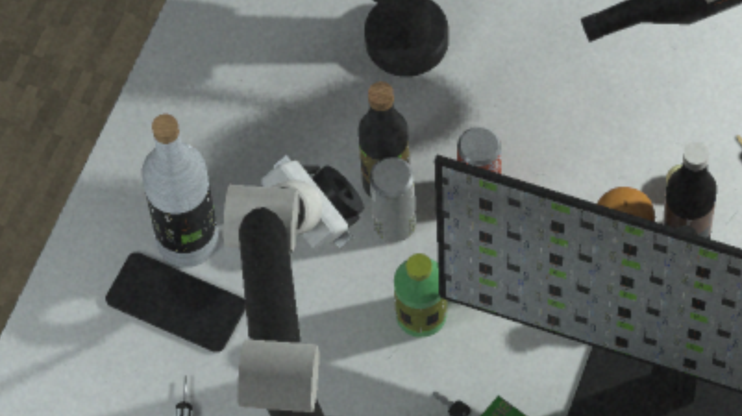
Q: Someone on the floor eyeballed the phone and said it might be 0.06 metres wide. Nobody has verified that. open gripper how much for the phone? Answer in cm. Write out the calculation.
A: Depth ≈ 390.8 cm
Edges: (163, 330), (188, 274)
Size in pixels = √((188 − 163)² + (330 − 274)²) = 61 px
Focal length ≈ 3220 px
True size = depth × size in pixels ÷ focal length = 390.8 × 61 ÷ 3220 = 7.4 cm
